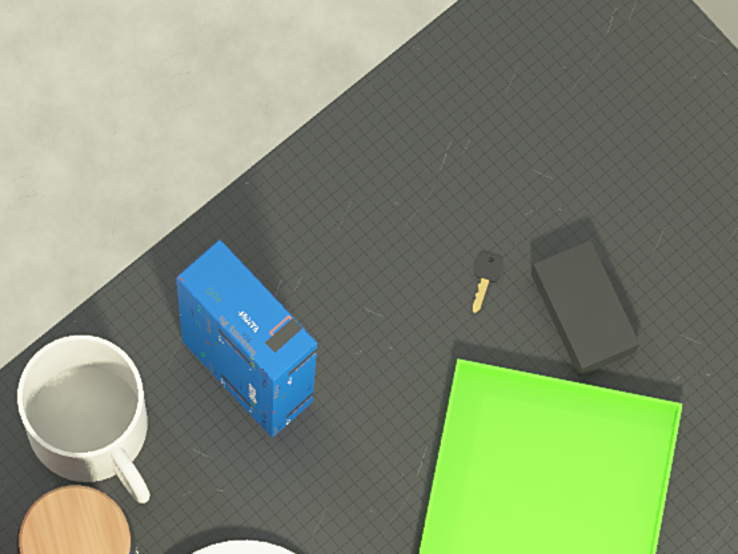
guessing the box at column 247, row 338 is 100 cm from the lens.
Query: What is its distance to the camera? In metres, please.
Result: 2.08
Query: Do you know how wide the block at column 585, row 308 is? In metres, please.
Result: 0.05
